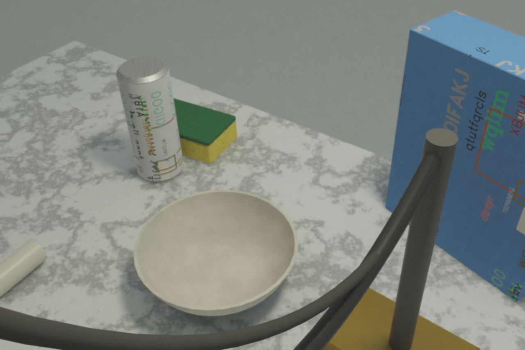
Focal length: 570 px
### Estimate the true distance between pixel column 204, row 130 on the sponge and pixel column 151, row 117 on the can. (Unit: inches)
about 3.6 in

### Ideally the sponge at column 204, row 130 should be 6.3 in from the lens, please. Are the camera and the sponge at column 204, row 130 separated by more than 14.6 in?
yep

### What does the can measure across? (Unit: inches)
about 2 in

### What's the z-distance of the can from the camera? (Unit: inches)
about 23.2 in

